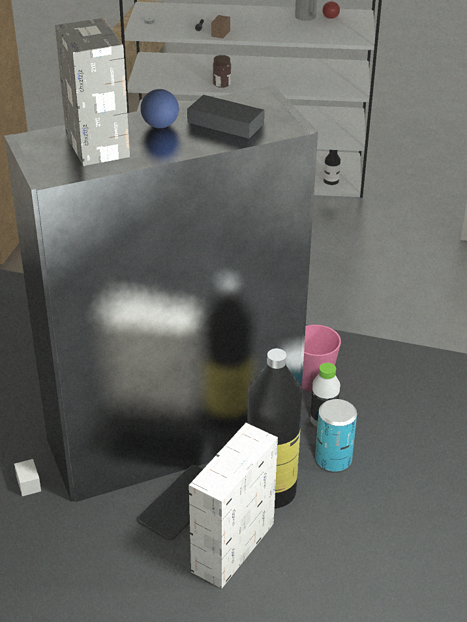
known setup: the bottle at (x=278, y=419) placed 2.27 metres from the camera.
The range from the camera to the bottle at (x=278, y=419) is 2.27 metres.
